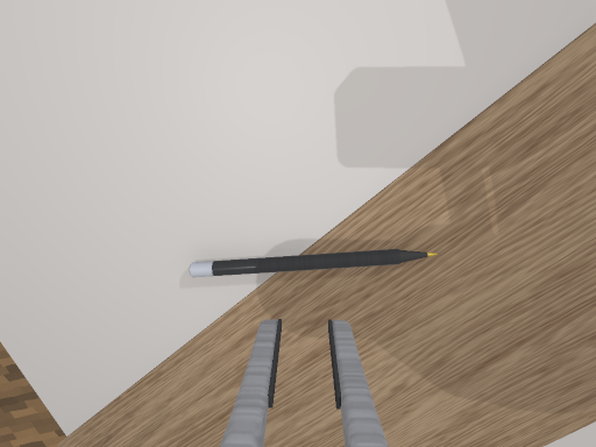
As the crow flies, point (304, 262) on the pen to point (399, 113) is 9.6cm.
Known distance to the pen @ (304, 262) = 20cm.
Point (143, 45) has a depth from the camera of 17.7cm.
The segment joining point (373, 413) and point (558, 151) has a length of 17.9cm.
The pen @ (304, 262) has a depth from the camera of 20cm.
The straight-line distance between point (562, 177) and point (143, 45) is 23.3cm.
